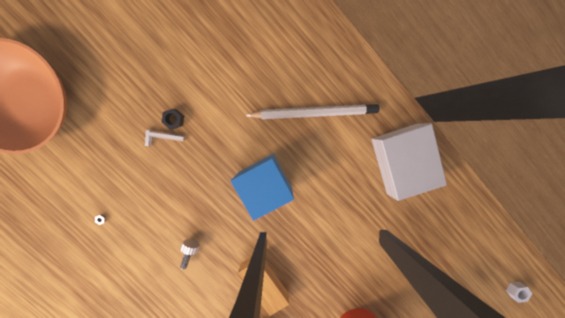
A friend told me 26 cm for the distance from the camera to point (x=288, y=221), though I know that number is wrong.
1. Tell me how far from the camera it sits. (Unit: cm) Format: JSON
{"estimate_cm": 27}
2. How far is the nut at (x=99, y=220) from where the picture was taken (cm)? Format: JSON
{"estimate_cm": 27}
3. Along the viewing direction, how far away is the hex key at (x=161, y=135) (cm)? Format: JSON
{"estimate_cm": 25}
